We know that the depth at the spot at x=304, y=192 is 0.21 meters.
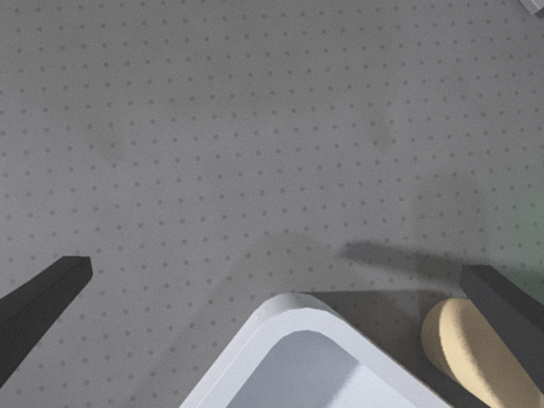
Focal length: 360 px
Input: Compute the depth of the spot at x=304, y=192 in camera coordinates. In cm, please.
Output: 21 cm
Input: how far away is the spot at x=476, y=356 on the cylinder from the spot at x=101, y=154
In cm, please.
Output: ~21.2 cm
